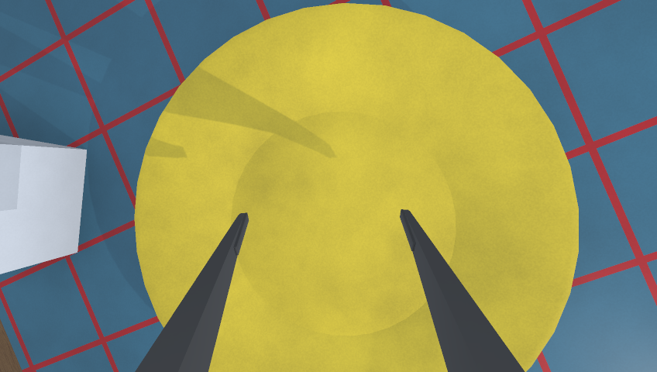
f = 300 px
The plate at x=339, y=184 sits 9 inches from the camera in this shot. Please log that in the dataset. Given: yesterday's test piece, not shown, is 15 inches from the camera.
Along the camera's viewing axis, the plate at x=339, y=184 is 9 inches out.
